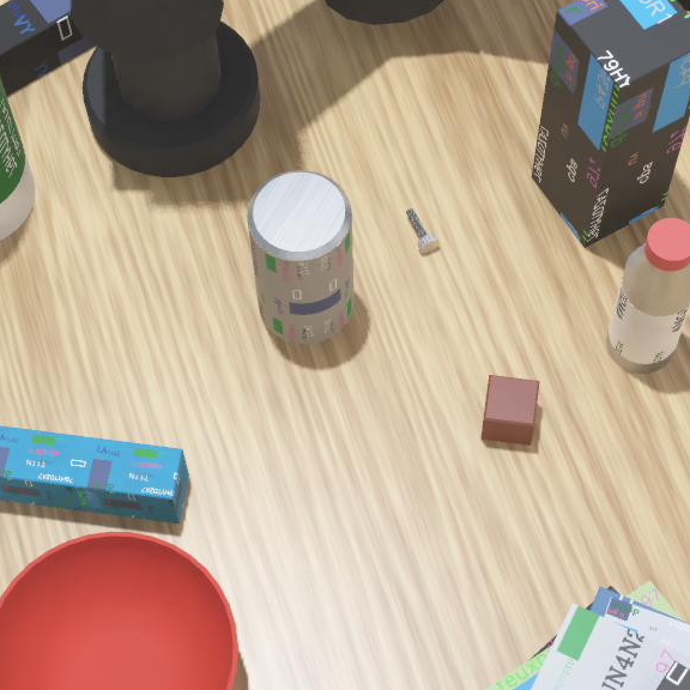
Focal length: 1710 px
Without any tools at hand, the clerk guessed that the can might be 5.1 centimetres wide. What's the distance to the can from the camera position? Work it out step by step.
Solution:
Actual size ≈ 6.4 cm
Endpoints: (253, 258), (352, 255)
Size in the image = √((352 - 253)² + (258 - 255)²) = 99 px
Distance from the camera = focal length · actual size / size in the image = 1710 · 6.4 / 99 = 110.5 cm
